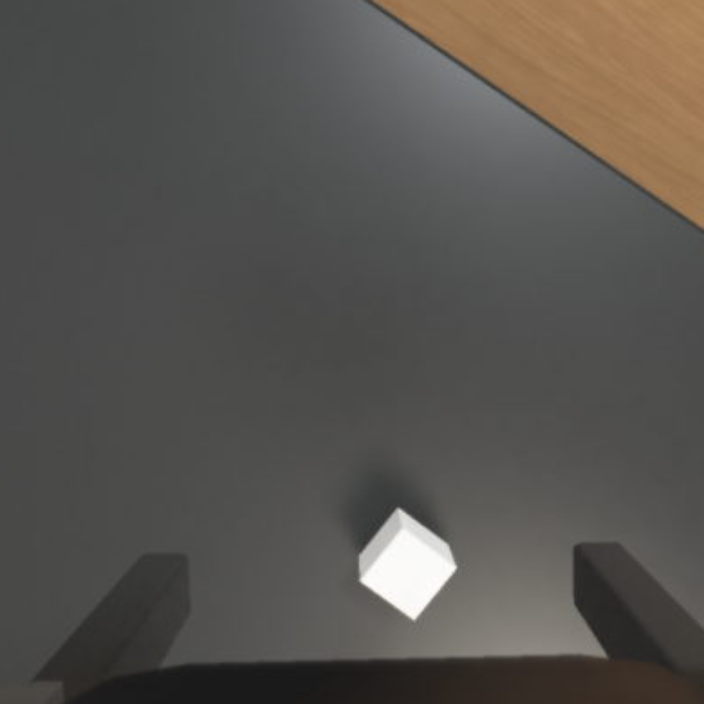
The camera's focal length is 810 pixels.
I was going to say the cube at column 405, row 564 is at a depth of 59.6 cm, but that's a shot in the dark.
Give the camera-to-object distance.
Approx. 26.5 cm.
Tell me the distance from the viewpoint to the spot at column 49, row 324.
Approx. 27.7 cm.
